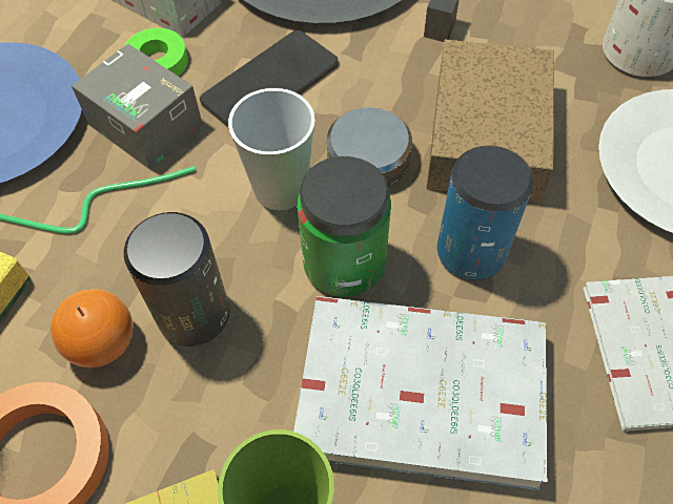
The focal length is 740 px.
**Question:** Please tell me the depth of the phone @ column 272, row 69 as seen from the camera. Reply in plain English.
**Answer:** Approximately 31.9 inches.

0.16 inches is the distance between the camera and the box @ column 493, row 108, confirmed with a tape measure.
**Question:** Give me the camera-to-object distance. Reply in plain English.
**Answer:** 0.16 inches can't be right. It looks like about 28.2 inches.

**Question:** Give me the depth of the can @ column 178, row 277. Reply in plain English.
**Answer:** Roughly 21.7 inches from the viewpoint.

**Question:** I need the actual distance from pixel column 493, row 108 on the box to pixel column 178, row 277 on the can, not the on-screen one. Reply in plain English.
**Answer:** They're about 14 inches apart.

